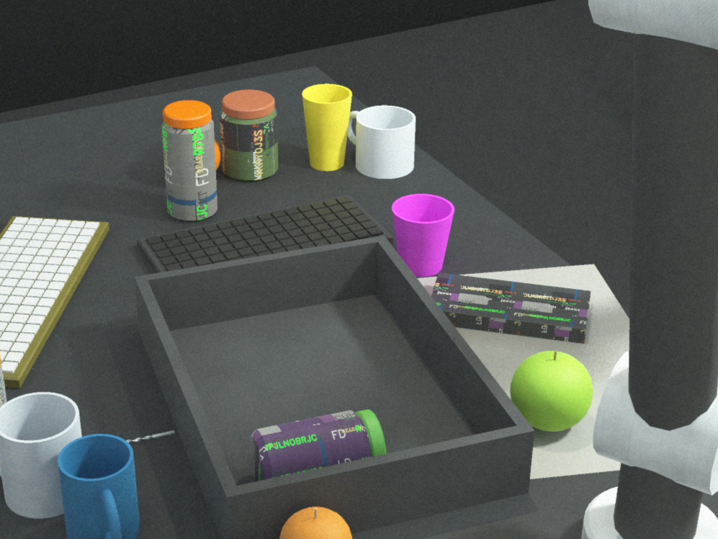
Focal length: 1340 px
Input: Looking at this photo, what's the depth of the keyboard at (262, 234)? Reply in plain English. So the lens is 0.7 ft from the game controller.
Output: About 5.6 ft from the camera.
